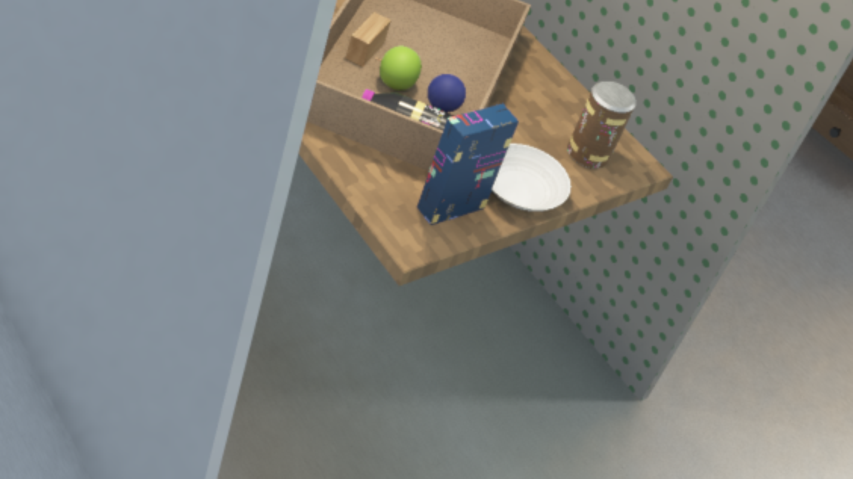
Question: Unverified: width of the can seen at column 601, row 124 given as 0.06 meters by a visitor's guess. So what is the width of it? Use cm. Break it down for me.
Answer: Depth ~ 183.9 cm
Edges: (581, 115), (621, 134)
Span in pixels = sqrt((621 - 581)**2 + (134 - 115)**2) = 44 px
Focal length ~ 1270 px
Real span = depth * span in pixels / focal length = 183.9 * 44 / 1270 = 6.4 cm
